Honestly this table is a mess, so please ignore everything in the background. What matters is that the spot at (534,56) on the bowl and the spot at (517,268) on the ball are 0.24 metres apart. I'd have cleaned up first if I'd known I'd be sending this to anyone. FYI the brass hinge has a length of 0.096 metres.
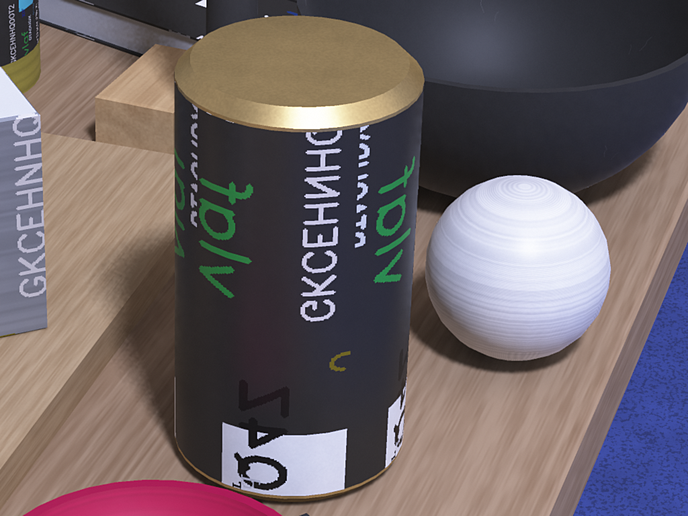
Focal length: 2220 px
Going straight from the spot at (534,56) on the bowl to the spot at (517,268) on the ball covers 0.24 metres.
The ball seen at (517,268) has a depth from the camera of 0.766 metres.
